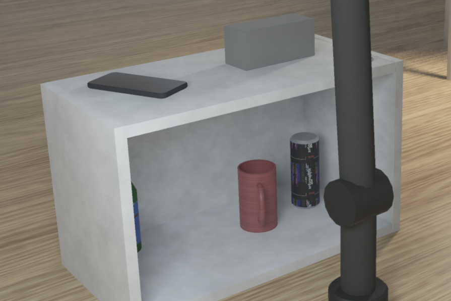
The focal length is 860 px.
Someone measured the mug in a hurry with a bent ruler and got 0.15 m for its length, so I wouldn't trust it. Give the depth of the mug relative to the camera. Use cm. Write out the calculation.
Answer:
Physical span ~ 12.8 cm
Endpoints: (256, 159), (259, 232)
Span in pixels = sqrt((259 - 256)**2 + (232 - 159)**2) = 73 px
Distance from the camera = focal length * physical span / span in pixels = 860 * 12.8 / 73 = 150.8 cm
